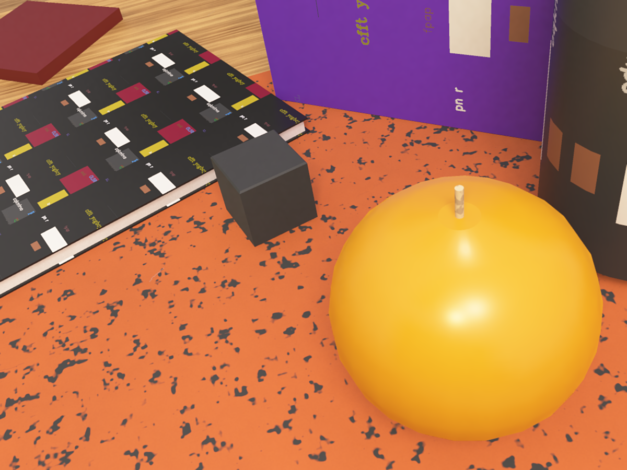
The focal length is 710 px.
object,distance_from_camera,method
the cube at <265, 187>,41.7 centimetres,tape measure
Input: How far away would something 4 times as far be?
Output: It works out to 166.8 centimetres.
